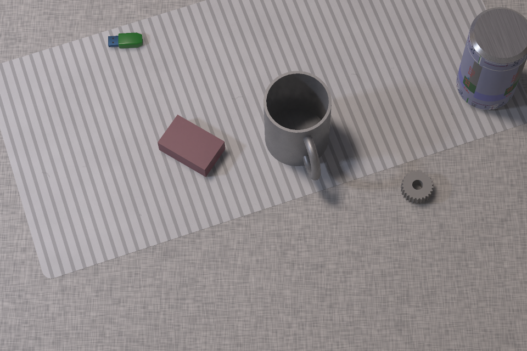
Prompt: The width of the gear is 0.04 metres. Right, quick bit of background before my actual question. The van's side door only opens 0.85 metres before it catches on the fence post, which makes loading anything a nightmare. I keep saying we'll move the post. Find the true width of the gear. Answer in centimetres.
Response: 4 cm

